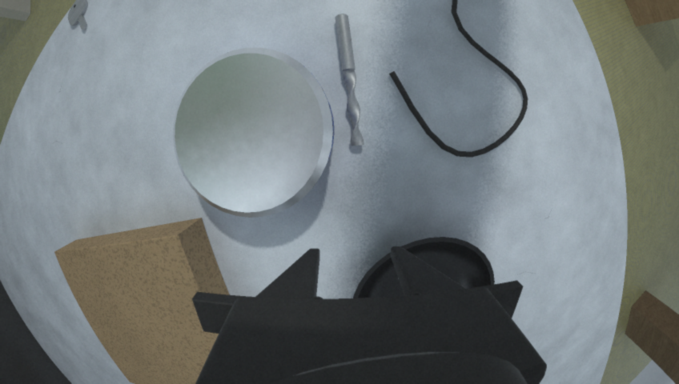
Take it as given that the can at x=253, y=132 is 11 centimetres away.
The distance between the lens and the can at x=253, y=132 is 11 centimetres.
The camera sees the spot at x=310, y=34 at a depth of 13 centimetres.
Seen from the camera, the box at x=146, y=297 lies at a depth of 14 centimetres.
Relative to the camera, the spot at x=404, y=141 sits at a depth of 14 centimetres.
